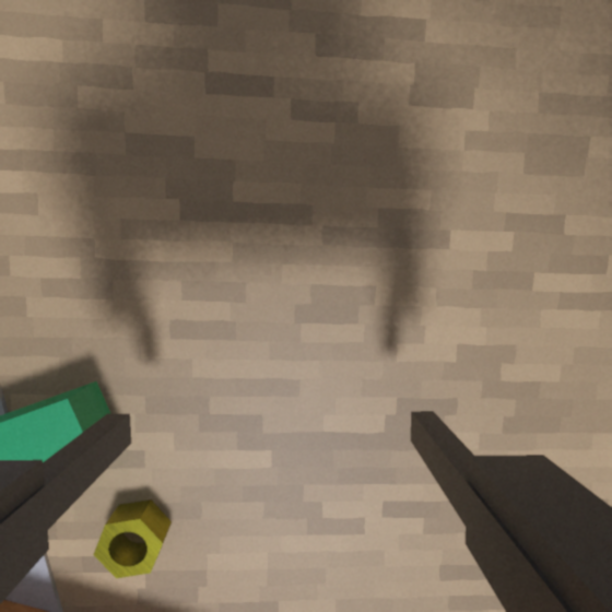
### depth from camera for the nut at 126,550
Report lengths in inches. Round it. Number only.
6

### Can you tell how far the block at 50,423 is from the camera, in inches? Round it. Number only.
5

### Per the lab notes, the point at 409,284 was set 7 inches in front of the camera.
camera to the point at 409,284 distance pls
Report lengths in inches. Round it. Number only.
7

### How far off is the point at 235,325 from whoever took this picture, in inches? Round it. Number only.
7

